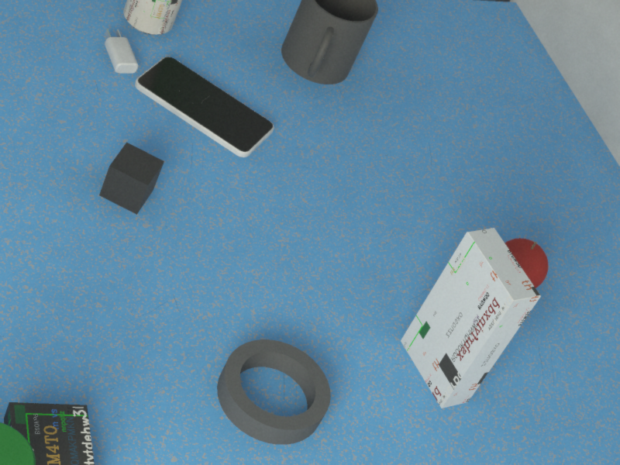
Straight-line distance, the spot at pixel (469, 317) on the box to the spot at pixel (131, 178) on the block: 0.37 metres.
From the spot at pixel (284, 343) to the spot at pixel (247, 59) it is 0.46 metres.
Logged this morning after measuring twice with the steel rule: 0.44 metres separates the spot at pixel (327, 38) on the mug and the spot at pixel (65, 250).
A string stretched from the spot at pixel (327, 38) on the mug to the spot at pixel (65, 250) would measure 0.44 metres.
